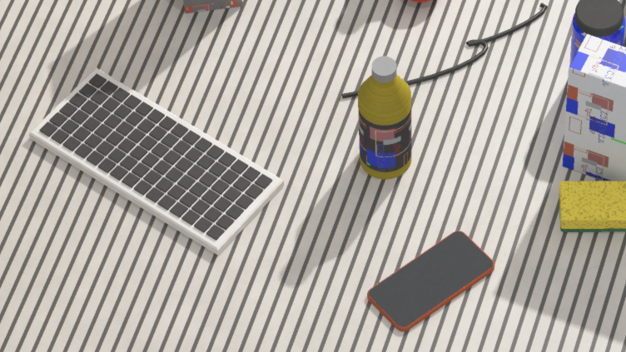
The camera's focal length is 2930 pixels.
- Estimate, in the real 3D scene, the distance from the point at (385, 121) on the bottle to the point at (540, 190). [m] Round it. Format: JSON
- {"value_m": 0.2}
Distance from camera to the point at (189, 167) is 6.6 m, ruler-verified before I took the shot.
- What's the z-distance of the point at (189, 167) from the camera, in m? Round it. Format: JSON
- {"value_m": 6.6}
